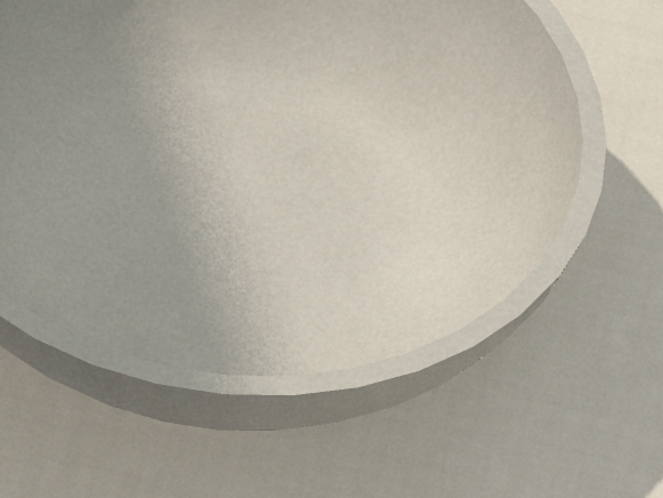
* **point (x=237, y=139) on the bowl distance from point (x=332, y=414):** 2.5 in.
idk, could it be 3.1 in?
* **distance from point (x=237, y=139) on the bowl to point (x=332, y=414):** 2.5 in.
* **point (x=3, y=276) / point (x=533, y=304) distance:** 2.7 in.
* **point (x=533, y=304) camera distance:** 21.6 in.
